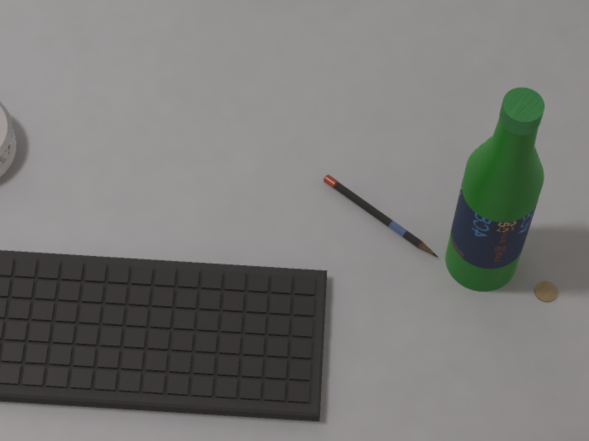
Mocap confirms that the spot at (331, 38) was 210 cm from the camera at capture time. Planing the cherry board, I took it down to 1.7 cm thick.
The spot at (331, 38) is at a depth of 210 cm.
